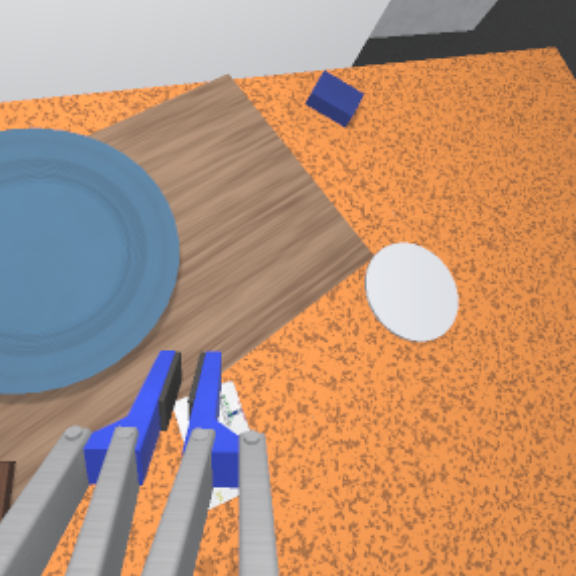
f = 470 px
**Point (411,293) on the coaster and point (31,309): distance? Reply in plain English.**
Measured point to point, point (411,293) on the coaster and point (31,309) are 353 mm apart.

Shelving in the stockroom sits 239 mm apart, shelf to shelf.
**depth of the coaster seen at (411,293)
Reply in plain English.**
The coaster seen at (411,293) sits 483 mm from the camera.

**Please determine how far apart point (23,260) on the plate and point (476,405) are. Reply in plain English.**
As the crow flies, point (23,260) on the plate to point (476,405) is 437 mm.

